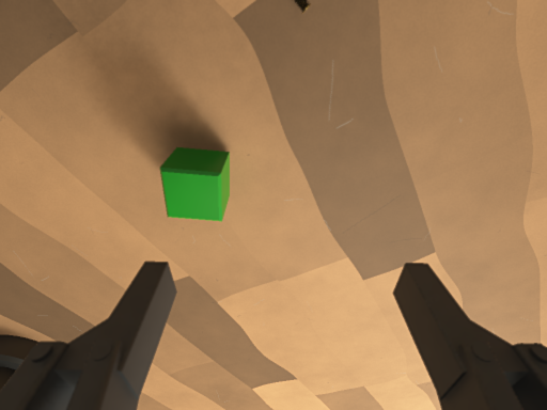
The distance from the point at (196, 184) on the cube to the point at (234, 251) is 7.5 cm.
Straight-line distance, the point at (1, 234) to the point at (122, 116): 13.3 cm.
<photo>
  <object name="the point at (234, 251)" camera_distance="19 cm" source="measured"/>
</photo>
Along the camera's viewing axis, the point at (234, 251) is 19 cm out.
